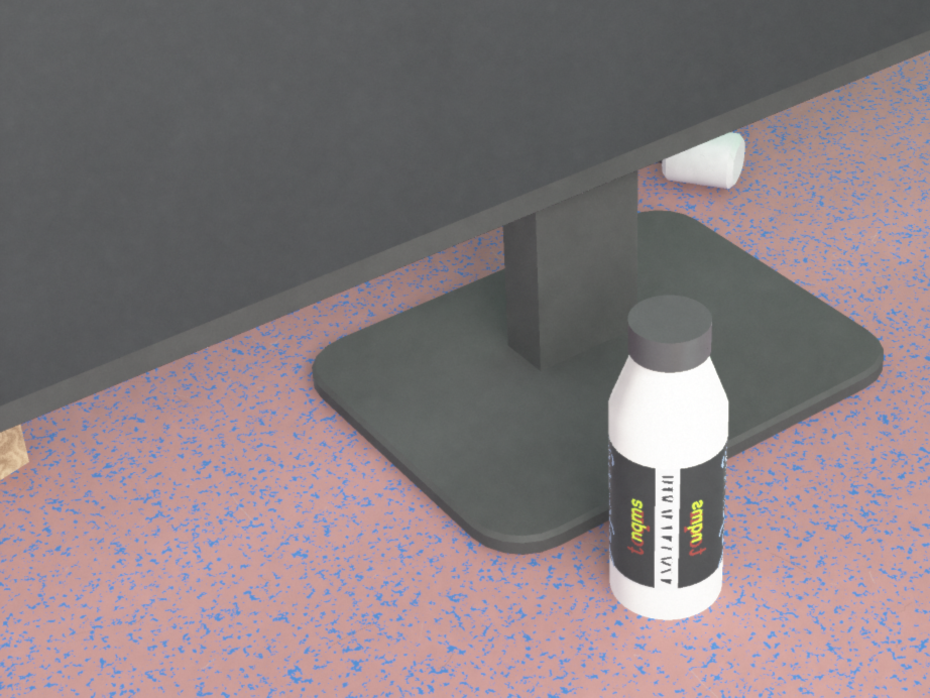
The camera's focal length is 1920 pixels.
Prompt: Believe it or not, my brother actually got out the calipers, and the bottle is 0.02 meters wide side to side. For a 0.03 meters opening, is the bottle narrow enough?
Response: Yes

